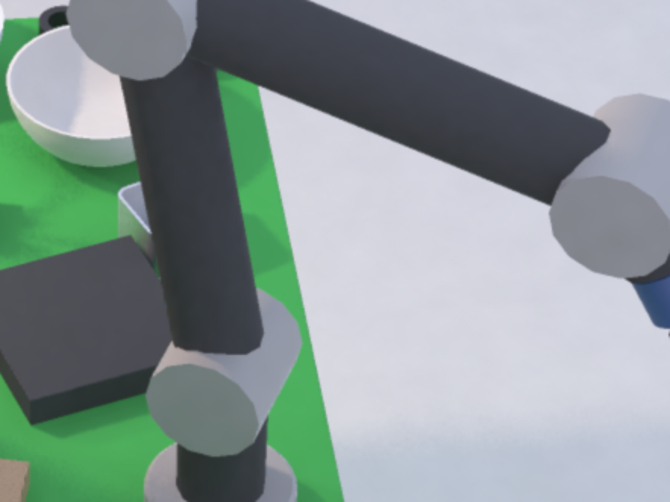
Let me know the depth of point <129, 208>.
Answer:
about 4.16 m
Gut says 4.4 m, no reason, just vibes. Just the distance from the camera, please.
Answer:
about 4.16 m
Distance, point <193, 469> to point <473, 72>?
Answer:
about 0.51 m
